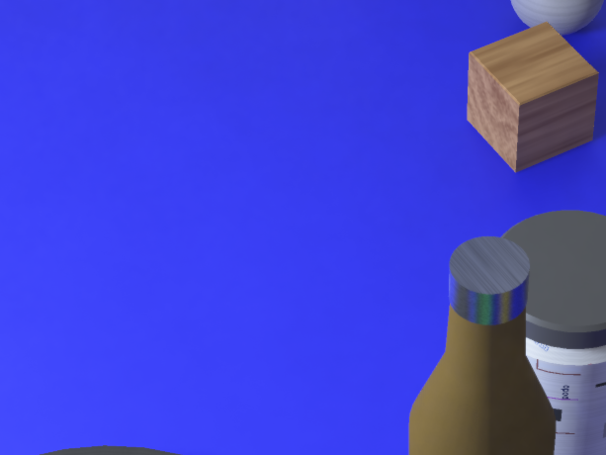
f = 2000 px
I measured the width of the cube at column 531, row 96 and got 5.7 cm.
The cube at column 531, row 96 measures 5.7 cm across.
